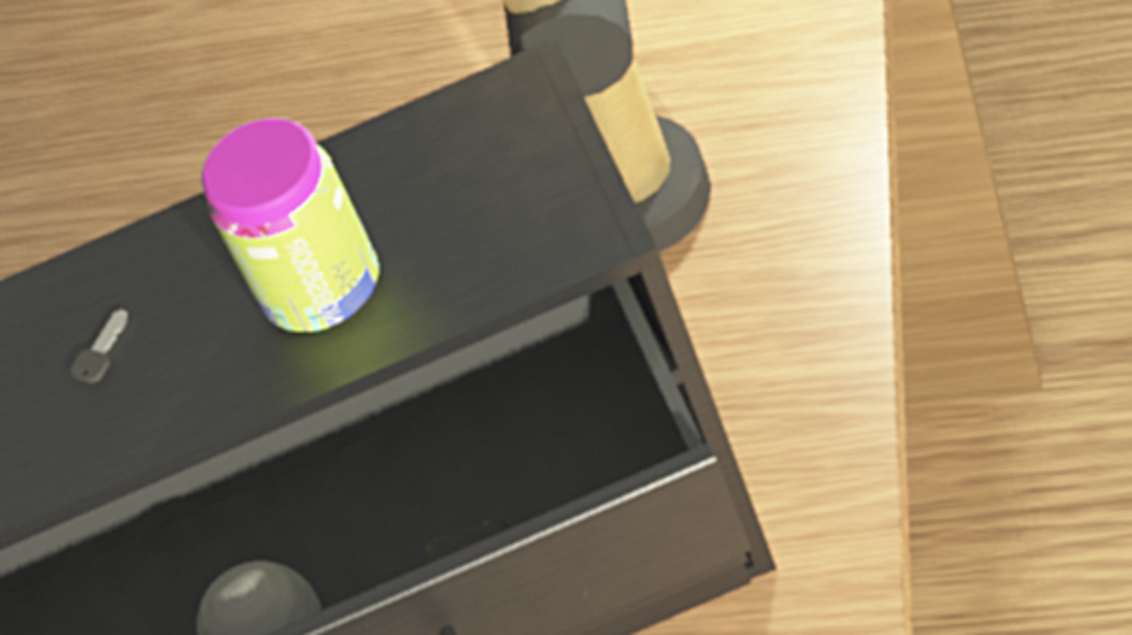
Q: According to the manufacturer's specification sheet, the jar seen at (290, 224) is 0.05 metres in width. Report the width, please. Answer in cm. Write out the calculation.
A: Actual size = 5.0 cm (your figure)
There's nothing to calculate: the width is 5.0 cm.
